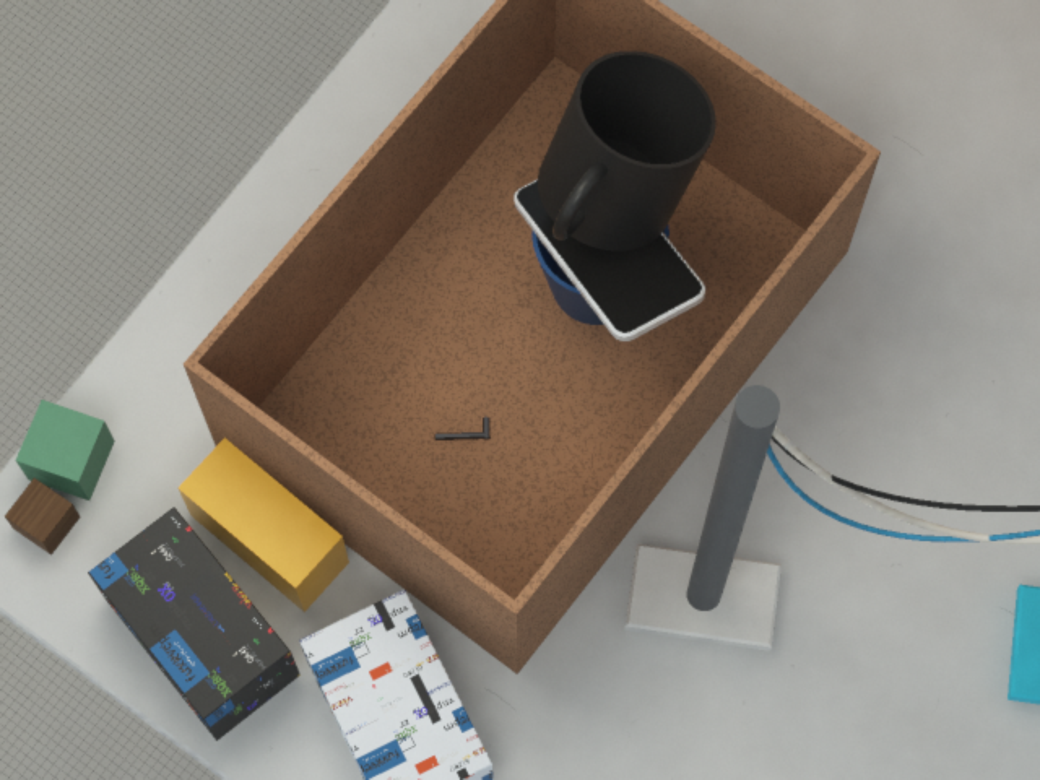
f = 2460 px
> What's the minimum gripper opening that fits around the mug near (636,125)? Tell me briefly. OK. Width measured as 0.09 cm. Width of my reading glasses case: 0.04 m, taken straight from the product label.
Roughly 0.09 m. The 0.09 cm figure must have the wrong number or unit.
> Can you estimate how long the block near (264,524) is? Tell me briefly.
0.12 m.
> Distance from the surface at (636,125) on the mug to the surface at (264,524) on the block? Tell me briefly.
Around 0.36 m, point to point.
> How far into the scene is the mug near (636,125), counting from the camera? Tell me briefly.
Around 1.61 m.
